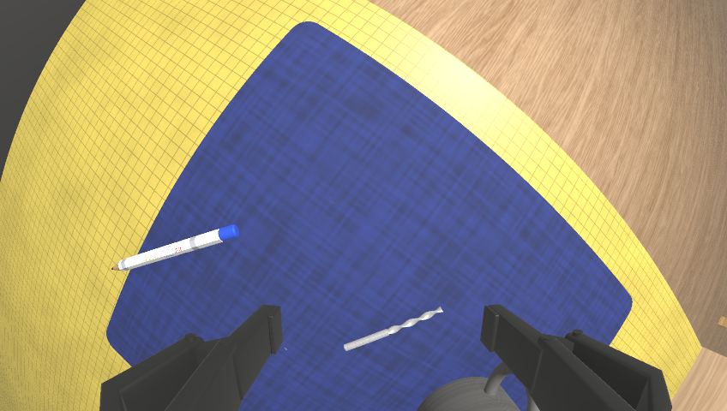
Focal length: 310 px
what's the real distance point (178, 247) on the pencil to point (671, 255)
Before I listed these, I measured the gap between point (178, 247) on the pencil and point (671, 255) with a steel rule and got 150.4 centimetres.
150.4 centimetres
